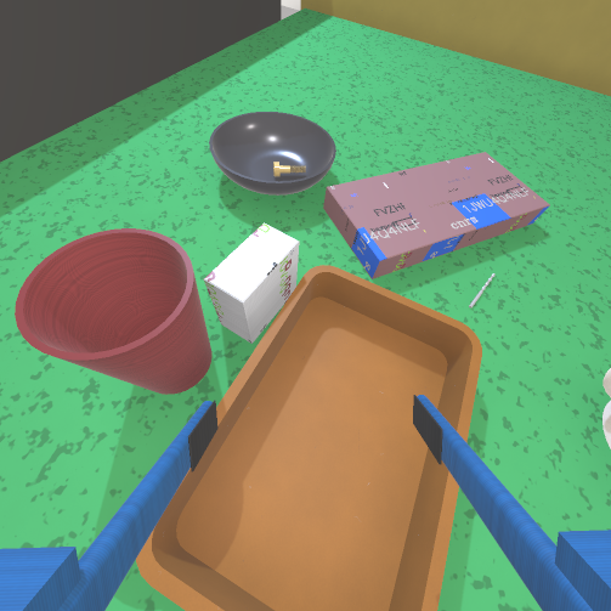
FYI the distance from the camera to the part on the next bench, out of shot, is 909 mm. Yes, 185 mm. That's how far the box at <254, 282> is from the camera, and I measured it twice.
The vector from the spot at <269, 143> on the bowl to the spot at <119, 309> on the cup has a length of 280 mm.
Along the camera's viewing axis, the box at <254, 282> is 185 mm out.
